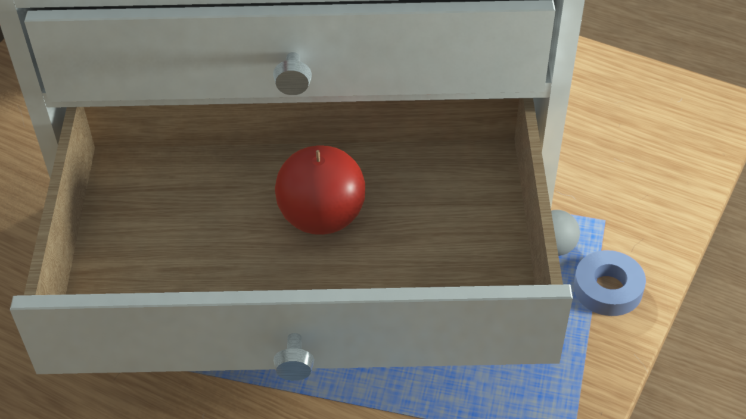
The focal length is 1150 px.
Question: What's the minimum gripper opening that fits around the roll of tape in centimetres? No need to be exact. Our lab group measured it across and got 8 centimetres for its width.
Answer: 8 centimetres

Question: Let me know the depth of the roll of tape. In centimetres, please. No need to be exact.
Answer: roughly 133 centimetres

